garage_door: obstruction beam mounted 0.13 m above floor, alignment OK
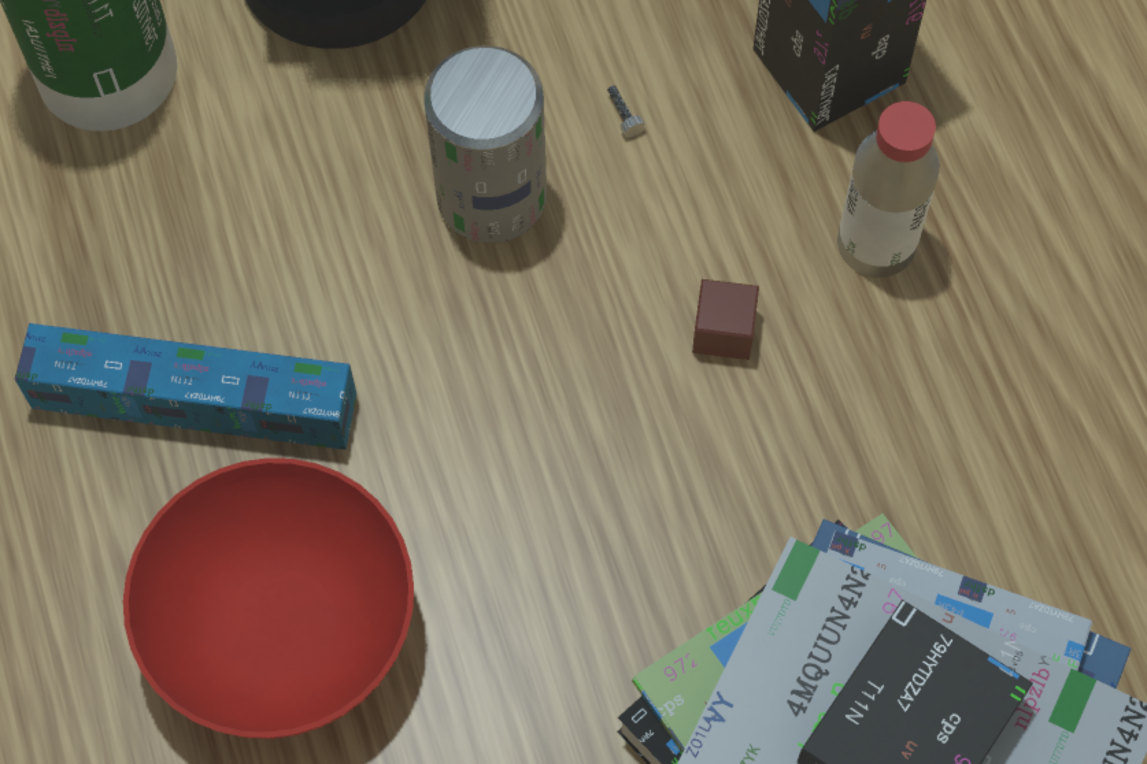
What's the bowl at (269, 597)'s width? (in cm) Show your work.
Depth ≈ 120.2 cm
Edge pixels: (166, 701), (372, 495)
Apparent span = √((372 - 166)² + (701 - 495)²) = 291 px
Focal length ≈ 2250 px
Actual span = depth × apparent span / focal length = 120.2 × 291 / 2250 = 15.5 cm
